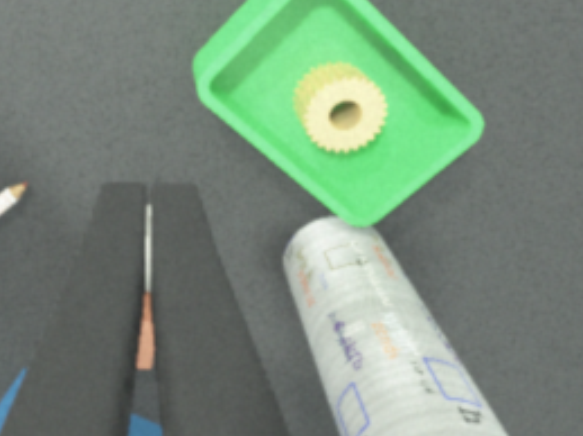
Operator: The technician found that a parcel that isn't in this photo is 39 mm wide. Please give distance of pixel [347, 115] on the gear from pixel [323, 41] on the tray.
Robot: 36 mm
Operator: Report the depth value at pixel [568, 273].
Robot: 365 mm
